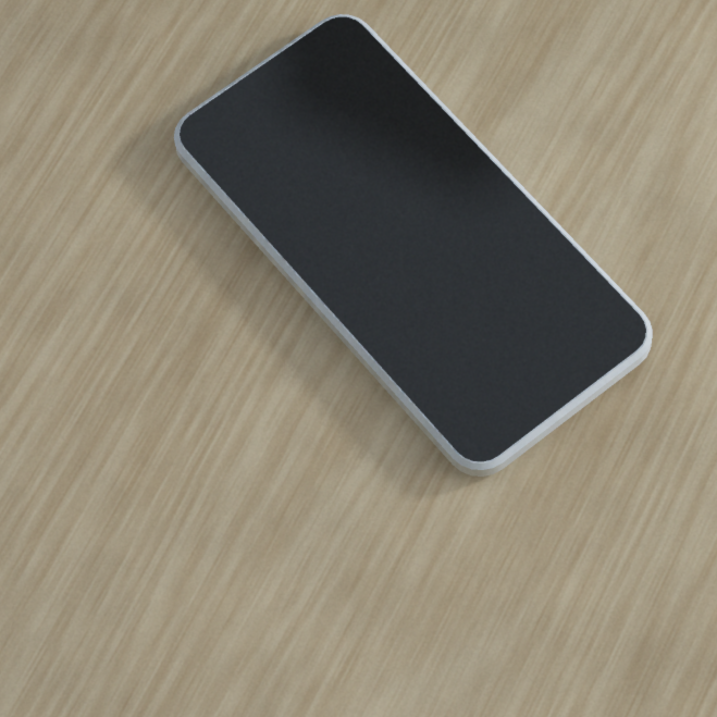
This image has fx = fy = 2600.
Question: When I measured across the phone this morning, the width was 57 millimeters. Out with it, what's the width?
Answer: 57 millimeters

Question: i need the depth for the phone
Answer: ~602 millimeters

